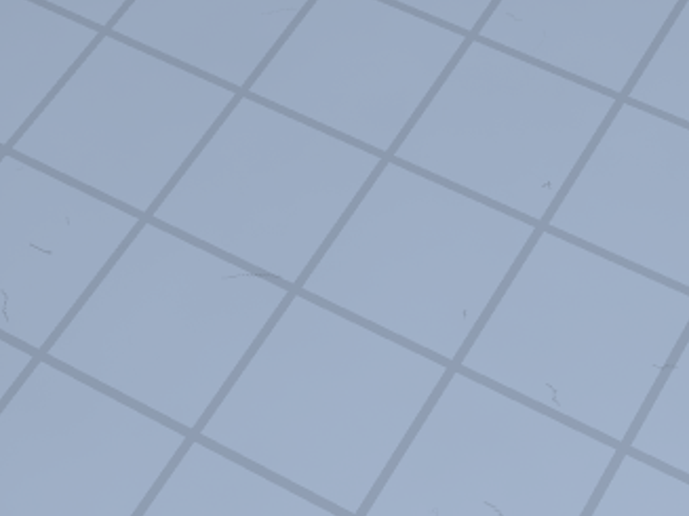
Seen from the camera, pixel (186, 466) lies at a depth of 18.2 inches.
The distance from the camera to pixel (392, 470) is 17.9 inches.
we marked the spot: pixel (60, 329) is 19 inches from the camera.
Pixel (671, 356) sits 18 inches from the camera.
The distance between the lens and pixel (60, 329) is 19 inches.
